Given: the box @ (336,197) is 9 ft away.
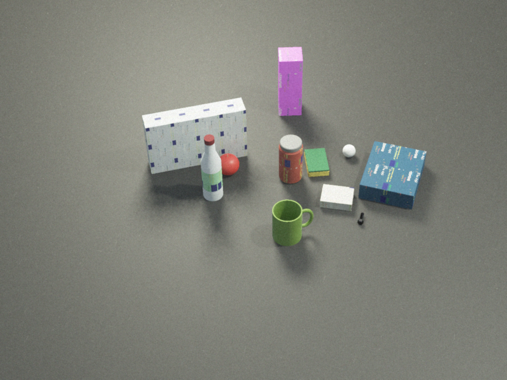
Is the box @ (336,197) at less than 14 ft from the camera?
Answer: yes
